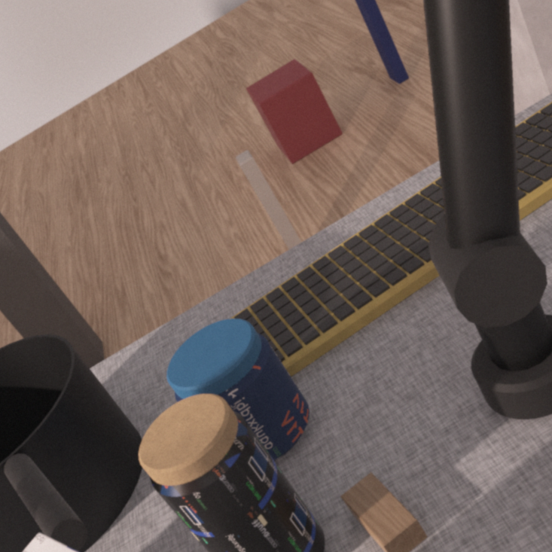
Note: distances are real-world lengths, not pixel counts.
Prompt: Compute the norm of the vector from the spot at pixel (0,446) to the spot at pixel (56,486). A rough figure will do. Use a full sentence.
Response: The direct distance between the spot at pixel (0,446) and the spot at pixel (56,486) works out to 8 in.

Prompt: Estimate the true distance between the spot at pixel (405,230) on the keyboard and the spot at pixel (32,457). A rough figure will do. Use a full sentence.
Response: A straight line from the spot at pixel (405,230) on the keyboard to the spot at pixel (32,457) would be 16 in long.

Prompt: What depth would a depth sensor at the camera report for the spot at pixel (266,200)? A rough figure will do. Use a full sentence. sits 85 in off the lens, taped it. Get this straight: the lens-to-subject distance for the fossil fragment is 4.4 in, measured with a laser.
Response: Along the camera's viewing axis, the spot at pixel (266,200) is 85 in out.

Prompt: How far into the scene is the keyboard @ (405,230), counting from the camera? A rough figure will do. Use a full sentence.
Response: The range from the camera to the keyboard @ (405,230) is 32 in.

